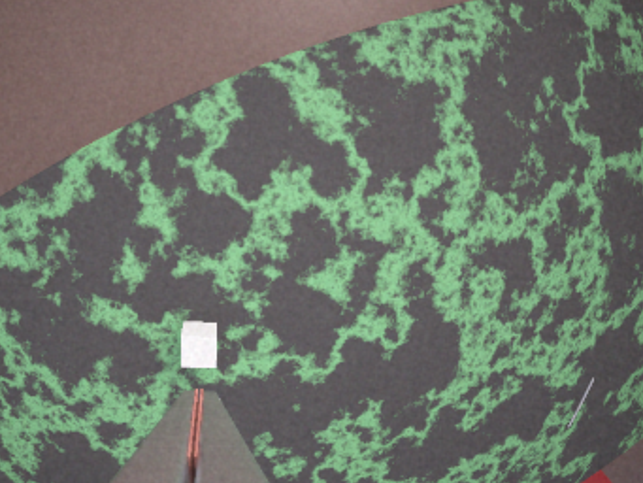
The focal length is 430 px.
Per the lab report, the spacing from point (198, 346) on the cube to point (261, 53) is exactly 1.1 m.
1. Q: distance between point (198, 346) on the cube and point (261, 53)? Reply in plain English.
Going straight from point (198, 346) on the cube to point (261, 53) covers 1.1 m.
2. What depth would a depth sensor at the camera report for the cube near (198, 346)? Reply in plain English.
The camera is separated from the cube near (198, 346) by 0.334 m.
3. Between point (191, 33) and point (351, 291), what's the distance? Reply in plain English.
Going straight from point (191, 33) to point (351, 291) covers 1.099 m.
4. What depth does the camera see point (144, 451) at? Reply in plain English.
The distance from the camera to point (144, 451) is 0.119 m.
